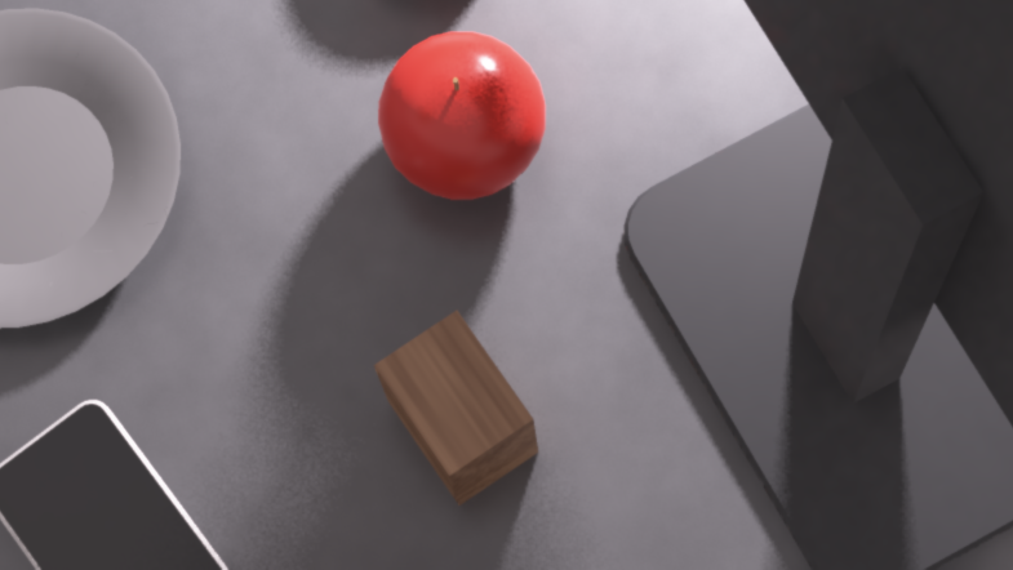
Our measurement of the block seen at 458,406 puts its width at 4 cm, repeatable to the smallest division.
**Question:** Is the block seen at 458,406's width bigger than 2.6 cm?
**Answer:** Yep

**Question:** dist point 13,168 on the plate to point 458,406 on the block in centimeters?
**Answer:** 22.6

